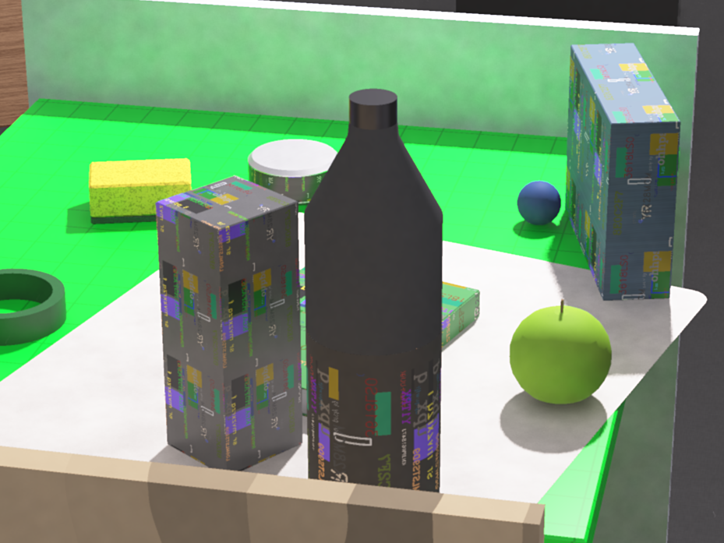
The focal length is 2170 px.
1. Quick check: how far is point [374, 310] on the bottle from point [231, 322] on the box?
About 0.17 meters.
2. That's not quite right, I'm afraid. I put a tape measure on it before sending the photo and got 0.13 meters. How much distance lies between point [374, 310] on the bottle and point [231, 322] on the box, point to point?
Using the given value, 0.13 meters.
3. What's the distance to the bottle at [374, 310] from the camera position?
1.03 meters from the camera.
